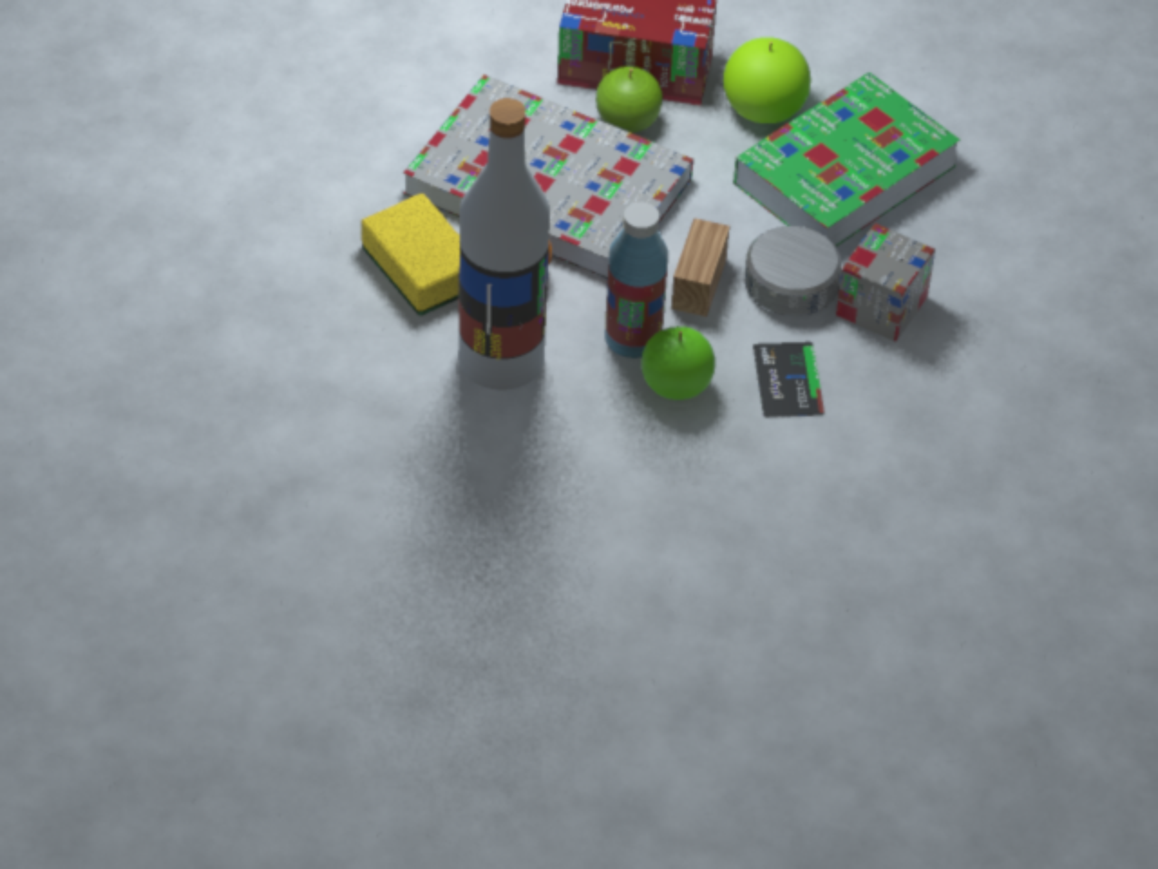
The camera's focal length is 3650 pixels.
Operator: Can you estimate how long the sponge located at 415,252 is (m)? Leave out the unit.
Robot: 0.11
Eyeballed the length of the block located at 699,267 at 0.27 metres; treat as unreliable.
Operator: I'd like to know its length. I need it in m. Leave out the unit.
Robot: 0.08
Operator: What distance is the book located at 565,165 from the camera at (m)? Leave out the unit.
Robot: 3.32
